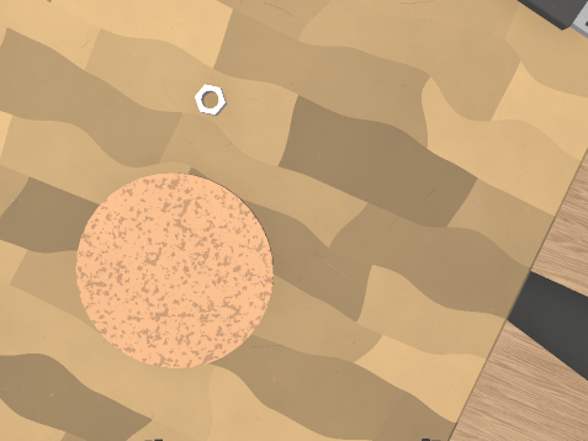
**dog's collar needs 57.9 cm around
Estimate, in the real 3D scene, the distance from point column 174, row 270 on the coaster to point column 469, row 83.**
Roughly 17 cm.

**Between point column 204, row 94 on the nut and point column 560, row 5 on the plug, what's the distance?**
Roughly 17 cm.

